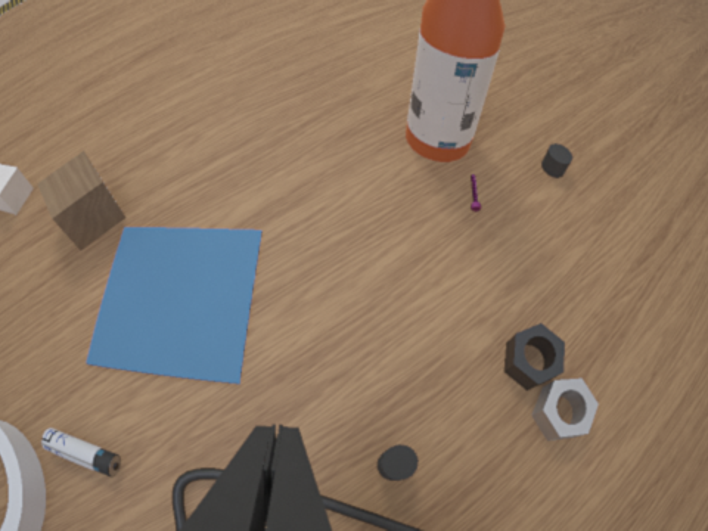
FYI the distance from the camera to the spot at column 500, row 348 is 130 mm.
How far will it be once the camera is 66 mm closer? 64 mm
